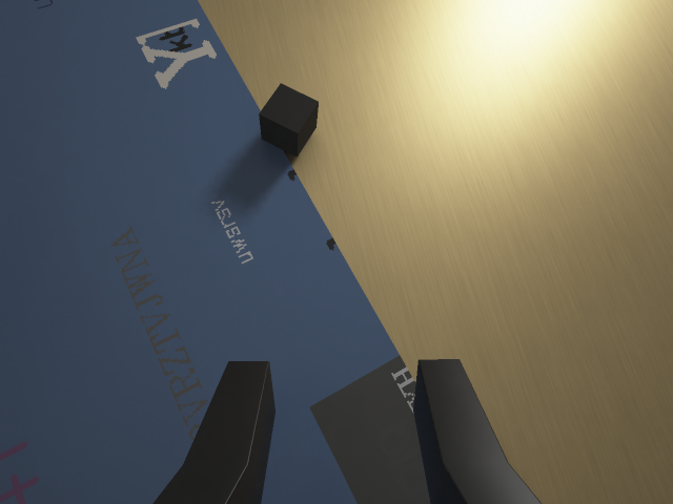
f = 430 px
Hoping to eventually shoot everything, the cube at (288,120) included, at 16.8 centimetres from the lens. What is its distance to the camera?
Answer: About 18.8 centimetres from the camera.
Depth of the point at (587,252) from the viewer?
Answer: Close to 20.6 centimetres.
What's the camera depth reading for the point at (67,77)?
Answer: Around 20.6 centimetres.
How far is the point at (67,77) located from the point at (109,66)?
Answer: Roughly 2 centimetres.
